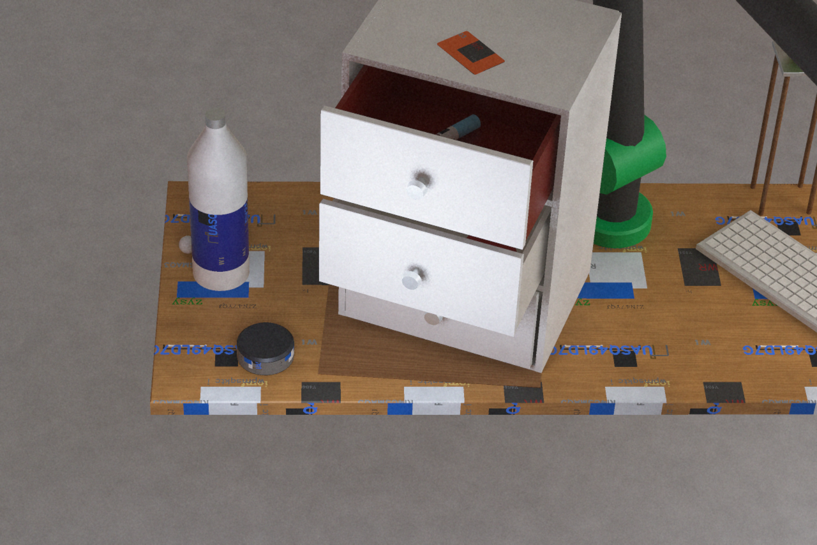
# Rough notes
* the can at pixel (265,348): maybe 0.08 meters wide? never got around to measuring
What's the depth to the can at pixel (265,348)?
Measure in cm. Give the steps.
Actual span ≈ 8.4 cm
Edges: (237, 348), (293, 348)
Span in pixels = 293 - 237 = 56 px
Focal length ≈ 2100 px
Distance from the camera = focal length * actual span / span in pixels = 2100 * 8.4 / 56 = 315.0 cm
